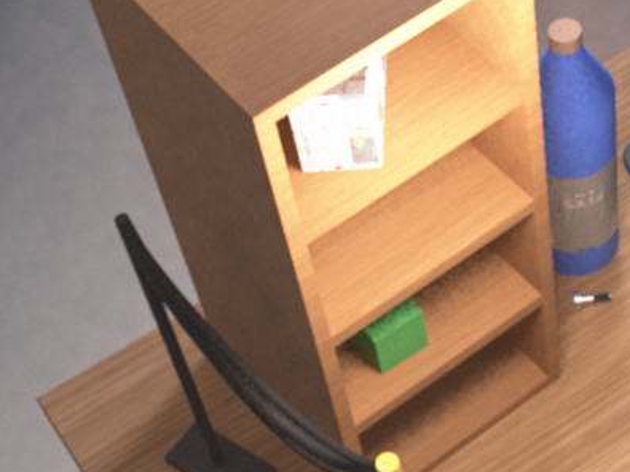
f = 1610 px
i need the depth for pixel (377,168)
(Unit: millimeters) ~1223 mm
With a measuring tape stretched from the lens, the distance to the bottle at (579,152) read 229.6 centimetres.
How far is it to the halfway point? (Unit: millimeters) 1148 mm
